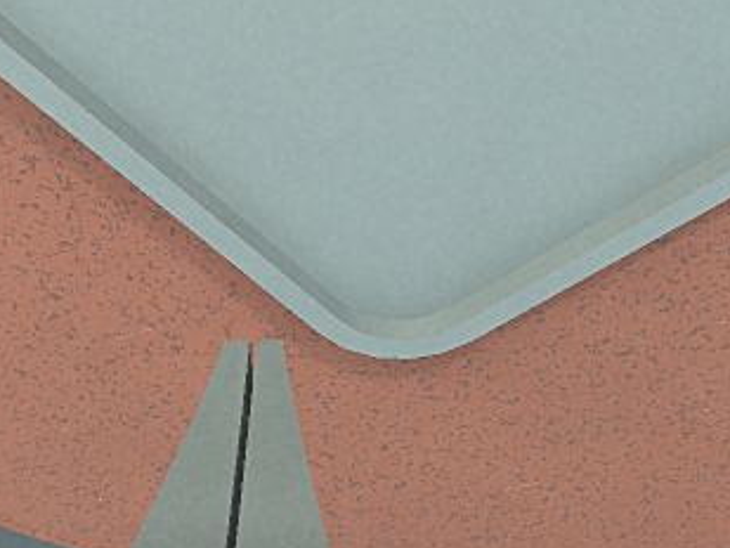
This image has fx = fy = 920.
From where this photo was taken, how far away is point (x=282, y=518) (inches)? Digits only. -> 4.2
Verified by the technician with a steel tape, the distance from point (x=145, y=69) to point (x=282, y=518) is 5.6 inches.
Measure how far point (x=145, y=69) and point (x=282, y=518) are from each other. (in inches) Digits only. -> 5.6
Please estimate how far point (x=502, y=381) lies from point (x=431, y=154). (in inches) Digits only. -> 3.8
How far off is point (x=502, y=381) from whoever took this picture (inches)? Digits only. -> 12
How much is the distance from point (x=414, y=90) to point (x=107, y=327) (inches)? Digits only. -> 4.9
